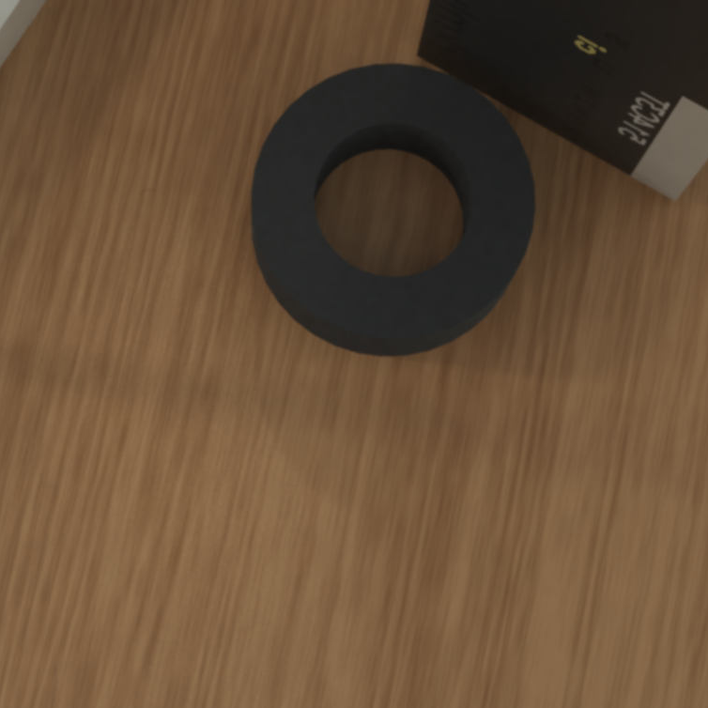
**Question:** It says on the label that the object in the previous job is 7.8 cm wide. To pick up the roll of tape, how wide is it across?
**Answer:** Close to 5.7 cm.

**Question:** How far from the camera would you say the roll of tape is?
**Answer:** I'd estimate 43.7 cm.

